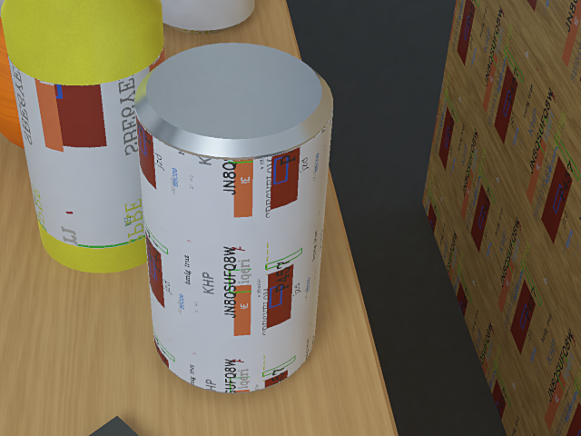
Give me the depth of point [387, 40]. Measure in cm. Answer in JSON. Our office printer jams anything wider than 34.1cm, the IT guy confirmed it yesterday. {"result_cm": 199.6}
